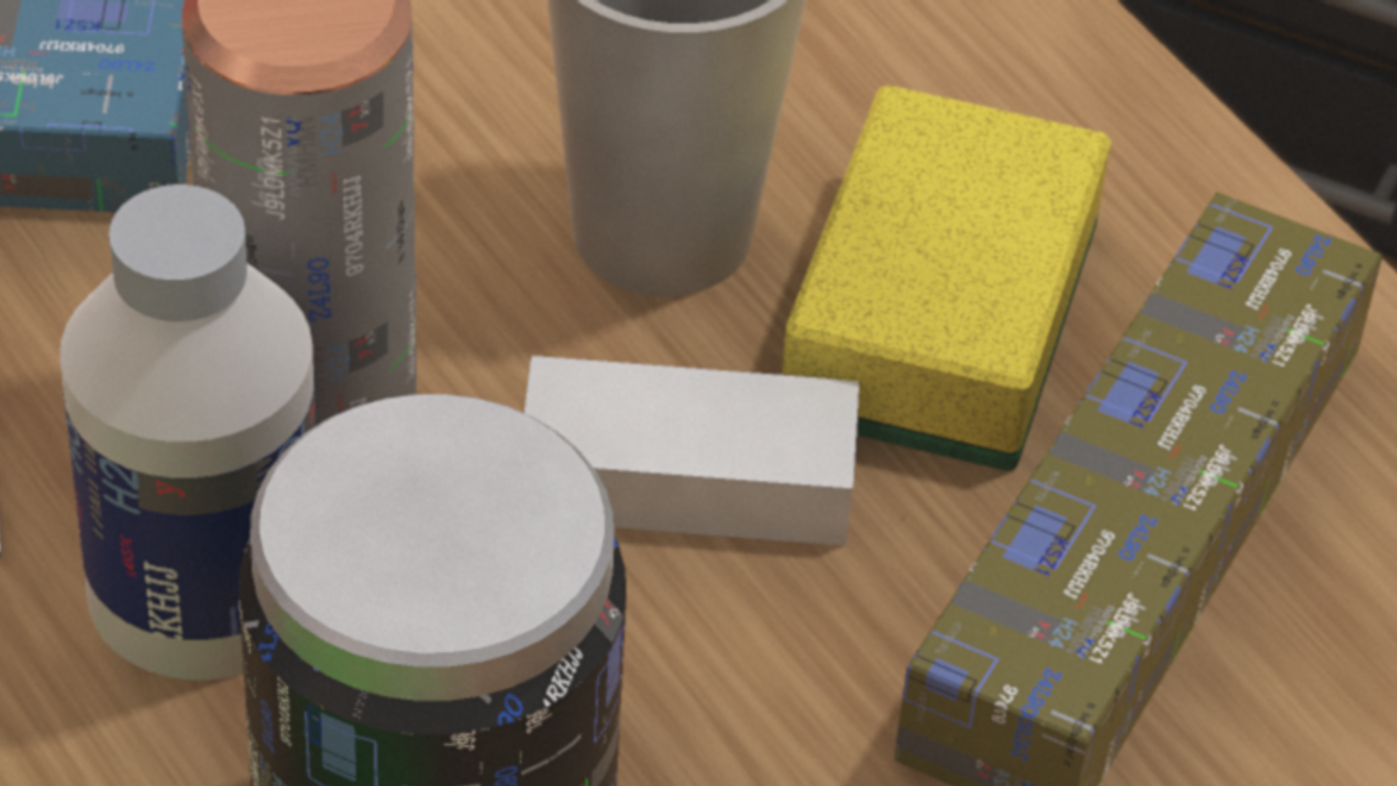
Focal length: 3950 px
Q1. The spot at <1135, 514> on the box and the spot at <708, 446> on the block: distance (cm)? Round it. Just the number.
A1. 11

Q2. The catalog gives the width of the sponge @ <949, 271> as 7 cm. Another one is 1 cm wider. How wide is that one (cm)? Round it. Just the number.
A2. 8

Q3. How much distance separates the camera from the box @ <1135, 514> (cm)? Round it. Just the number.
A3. 101

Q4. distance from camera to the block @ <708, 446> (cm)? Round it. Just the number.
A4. 105

